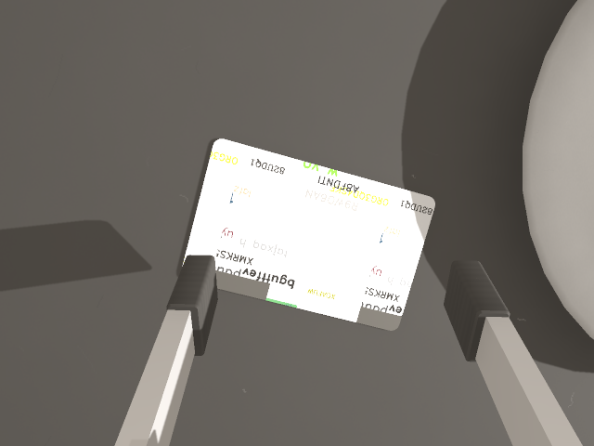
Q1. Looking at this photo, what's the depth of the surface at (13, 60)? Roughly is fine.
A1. Approximately 17 centimeters

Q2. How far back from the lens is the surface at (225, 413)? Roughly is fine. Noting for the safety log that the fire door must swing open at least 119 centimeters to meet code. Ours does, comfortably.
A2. Approximately 19 centimeters

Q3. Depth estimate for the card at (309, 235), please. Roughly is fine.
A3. Approximately 18 centimeters

